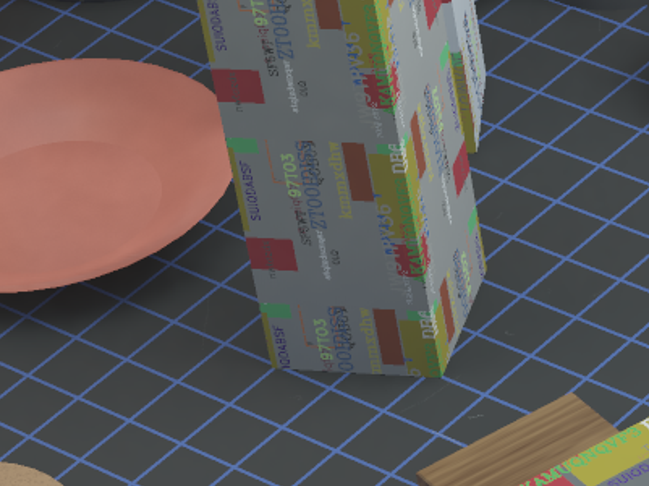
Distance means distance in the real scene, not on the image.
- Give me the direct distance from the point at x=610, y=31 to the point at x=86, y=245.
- 25 centimetres
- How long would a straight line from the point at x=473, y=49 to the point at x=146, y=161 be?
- 15 centimetres
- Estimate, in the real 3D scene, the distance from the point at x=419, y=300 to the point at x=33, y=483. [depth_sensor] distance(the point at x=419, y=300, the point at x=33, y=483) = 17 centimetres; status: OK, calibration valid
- 17 centimetres
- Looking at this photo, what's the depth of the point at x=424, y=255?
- 201 centimetres
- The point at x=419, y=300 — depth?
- 201 centimetres
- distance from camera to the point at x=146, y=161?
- 219 centimetres
